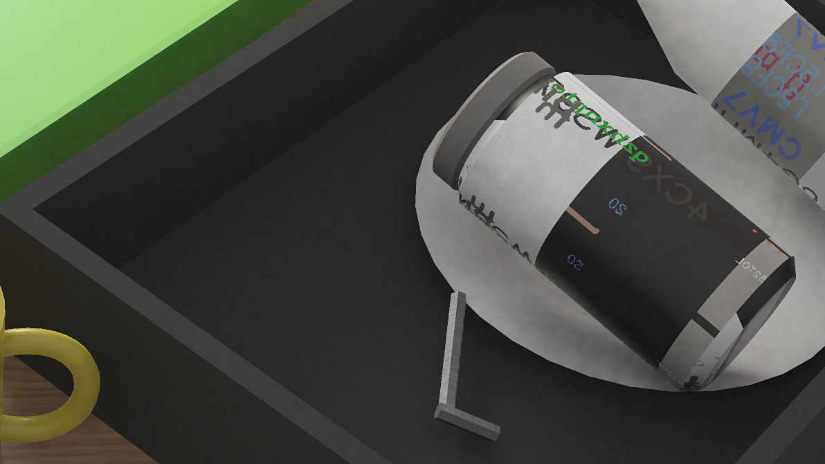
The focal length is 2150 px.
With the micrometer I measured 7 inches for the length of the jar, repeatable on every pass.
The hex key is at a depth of 40 inches.
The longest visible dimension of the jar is 7 inches.
